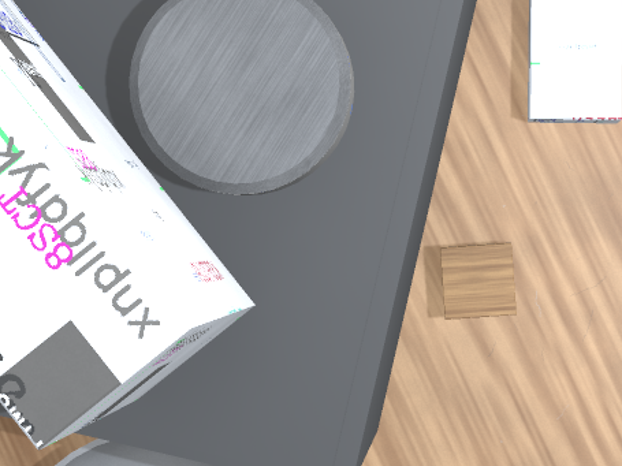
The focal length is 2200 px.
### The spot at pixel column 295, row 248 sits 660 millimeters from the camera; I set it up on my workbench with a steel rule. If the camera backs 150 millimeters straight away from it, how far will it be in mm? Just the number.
810

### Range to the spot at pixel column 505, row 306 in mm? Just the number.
812

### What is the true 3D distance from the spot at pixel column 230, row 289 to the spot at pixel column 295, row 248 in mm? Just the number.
35

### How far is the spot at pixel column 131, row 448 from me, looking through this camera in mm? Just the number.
833

